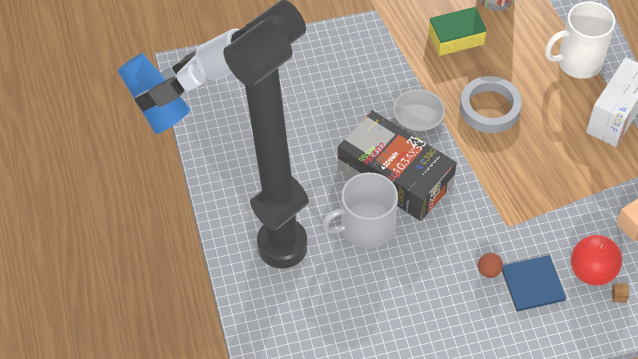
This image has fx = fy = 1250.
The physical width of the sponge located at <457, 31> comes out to 0.09 m.
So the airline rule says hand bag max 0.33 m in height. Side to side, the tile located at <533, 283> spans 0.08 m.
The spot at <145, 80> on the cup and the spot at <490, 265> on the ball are 0.59 m apart.
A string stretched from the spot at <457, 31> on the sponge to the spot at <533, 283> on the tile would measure 0.48 m.
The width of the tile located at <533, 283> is 0.08 m.
